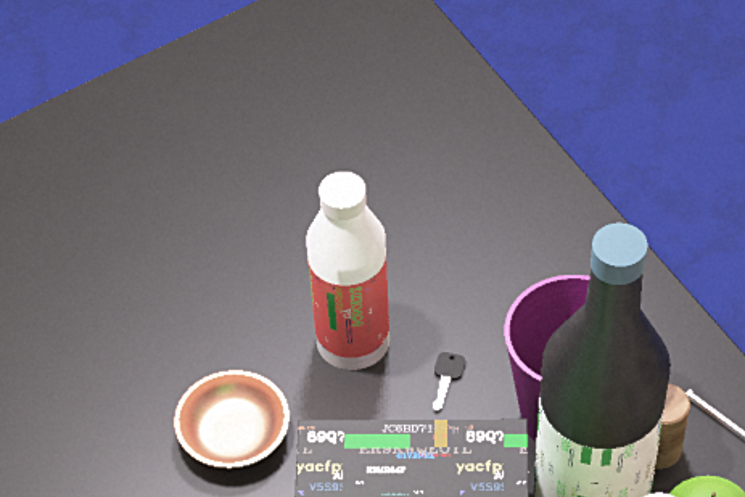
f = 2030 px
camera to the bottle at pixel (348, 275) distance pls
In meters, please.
Depth: 1.36 m.
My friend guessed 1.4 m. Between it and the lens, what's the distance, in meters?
Looks like 1.36 m.
